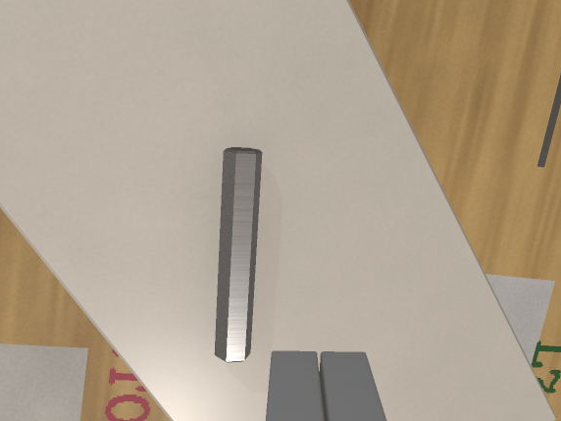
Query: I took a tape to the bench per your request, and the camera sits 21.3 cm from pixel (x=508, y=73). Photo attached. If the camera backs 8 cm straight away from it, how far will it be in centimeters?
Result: 29.3 cm
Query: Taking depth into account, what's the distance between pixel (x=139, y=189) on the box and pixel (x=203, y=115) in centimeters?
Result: 2.6 cm
